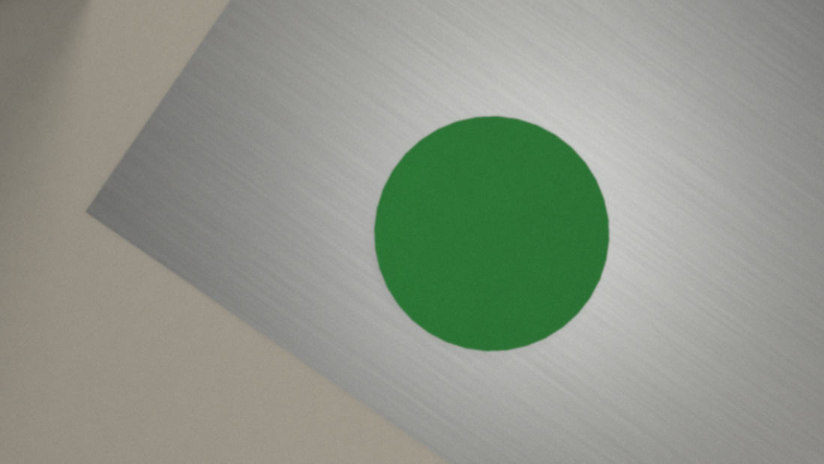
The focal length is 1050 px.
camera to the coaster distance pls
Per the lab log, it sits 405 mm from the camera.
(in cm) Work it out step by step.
Depth = 40.5 cm (from the question)
There's nothing to calculate: the depth is 40.5 cm.
